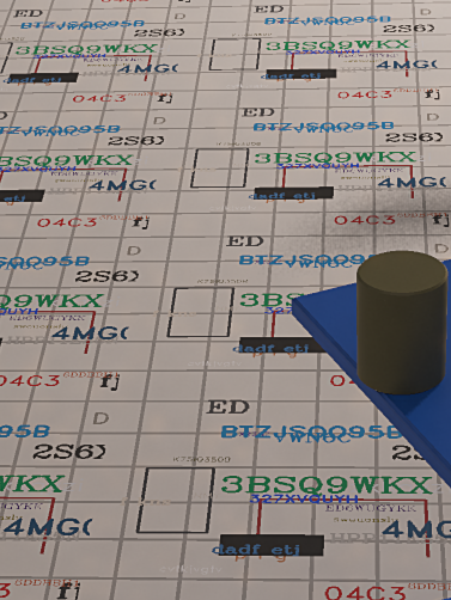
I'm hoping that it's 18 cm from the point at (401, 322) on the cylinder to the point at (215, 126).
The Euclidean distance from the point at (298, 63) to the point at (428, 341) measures 58.6 cm.
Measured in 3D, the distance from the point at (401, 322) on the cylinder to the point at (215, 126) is 51.7 cm.
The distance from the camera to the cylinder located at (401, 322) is 62.9 cm.
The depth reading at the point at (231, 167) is 108.7 cm.
